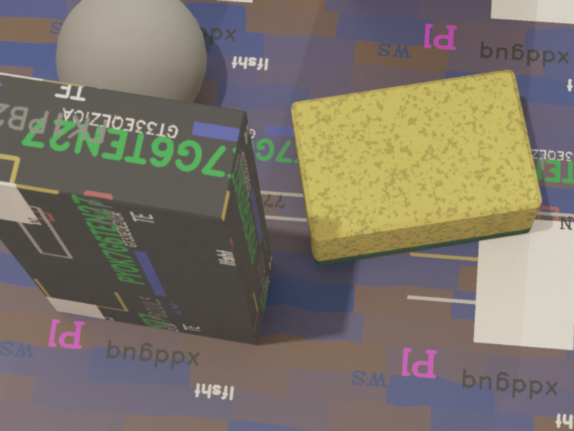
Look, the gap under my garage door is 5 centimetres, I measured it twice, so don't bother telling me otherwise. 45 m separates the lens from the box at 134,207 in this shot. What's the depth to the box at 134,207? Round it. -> It looks closer to 45 centimetres, so I'd double-check that 45 m.
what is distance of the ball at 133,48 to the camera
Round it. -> About 59 centimetres.
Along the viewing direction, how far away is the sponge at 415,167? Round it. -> About 60 centimetres.
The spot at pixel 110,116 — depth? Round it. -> About 46 centimetres.
